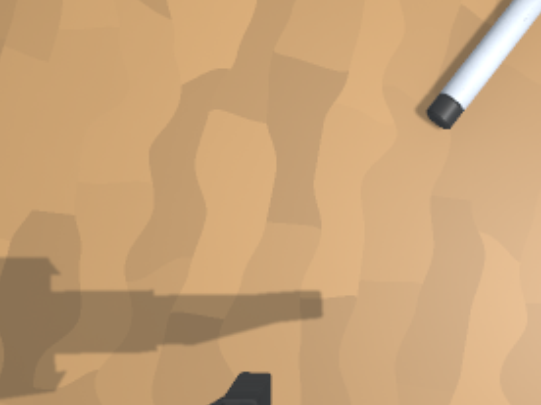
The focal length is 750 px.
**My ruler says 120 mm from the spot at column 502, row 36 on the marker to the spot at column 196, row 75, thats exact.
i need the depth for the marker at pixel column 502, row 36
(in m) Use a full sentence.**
The camera is 0.279 metres from the marker at pixel column 502, row 36.

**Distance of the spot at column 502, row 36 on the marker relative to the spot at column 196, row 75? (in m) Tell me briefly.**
From what you told me, 0.12 metres.

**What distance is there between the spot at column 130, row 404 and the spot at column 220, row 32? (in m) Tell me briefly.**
I get 0.143 metres.

